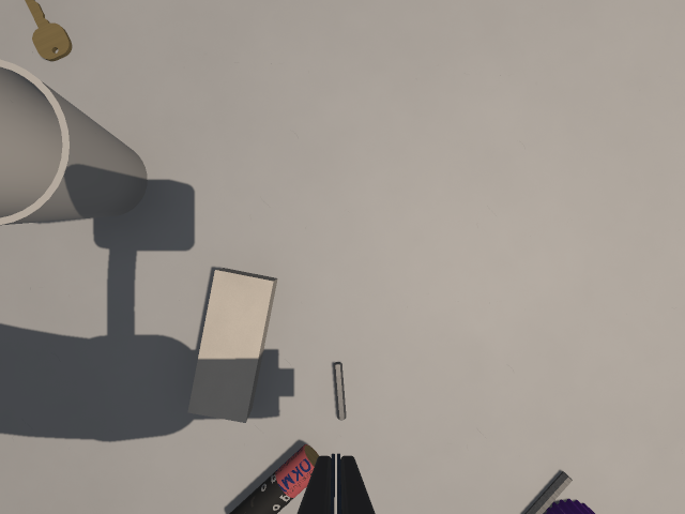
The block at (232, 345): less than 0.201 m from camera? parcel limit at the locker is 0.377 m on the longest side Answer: No.
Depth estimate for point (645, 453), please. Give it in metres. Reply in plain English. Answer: The z-distance from the camera to point (645, 453) is 0.286 m.
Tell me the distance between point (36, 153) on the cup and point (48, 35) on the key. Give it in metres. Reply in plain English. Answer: The segment joining point (36, 153) on the cup and point (48, 35) on the key has a length of 0.09 m.
